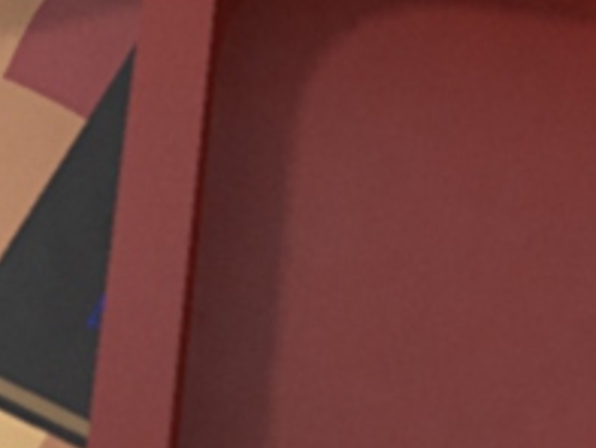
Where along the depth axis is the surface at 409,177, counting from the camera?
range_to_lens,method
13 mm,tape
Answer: Roughly 13.4 cm. The 13 mm figure must have the wrong number or unit.
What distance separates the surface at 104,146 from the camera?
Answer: 13.5 cm.
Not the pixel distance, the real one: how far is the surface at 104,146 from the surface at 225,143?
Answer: 1.6 cm.
